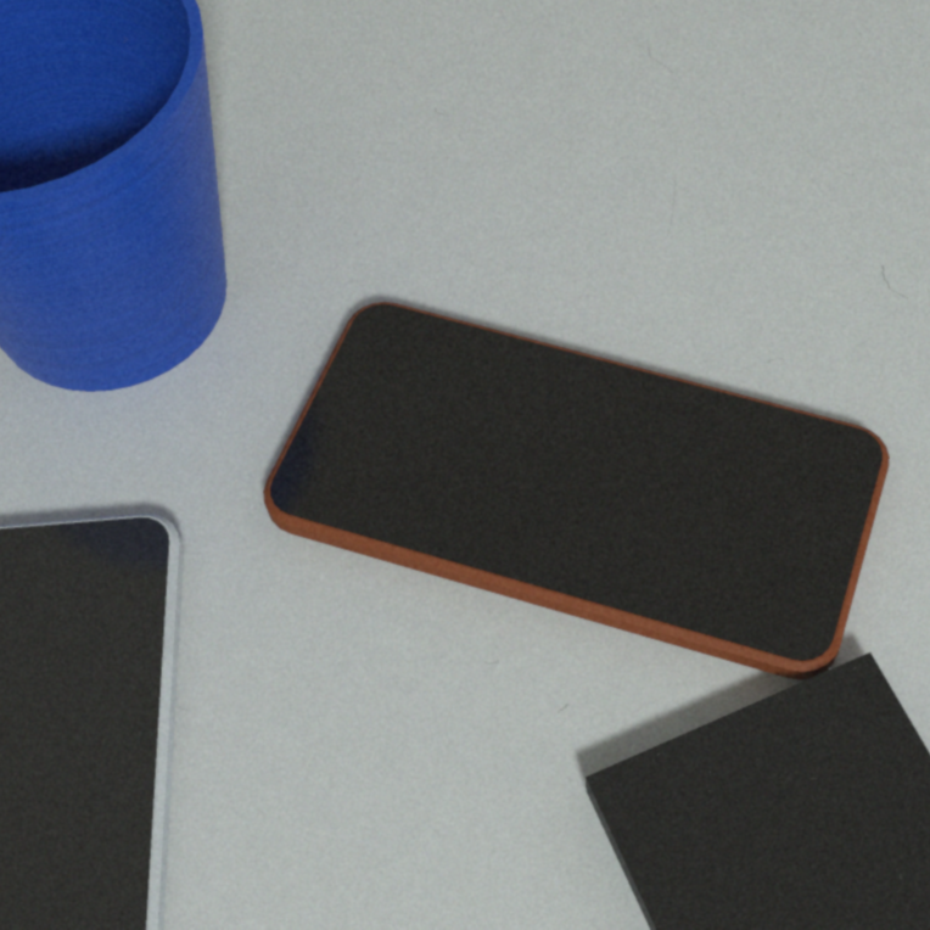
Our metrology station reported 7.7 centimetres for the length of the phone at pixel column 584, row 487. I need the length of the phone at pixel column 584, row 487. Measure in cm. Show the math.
Real span: about 7.7 cm, as given
No estimate is needed, so the answer is 7.7 cm.
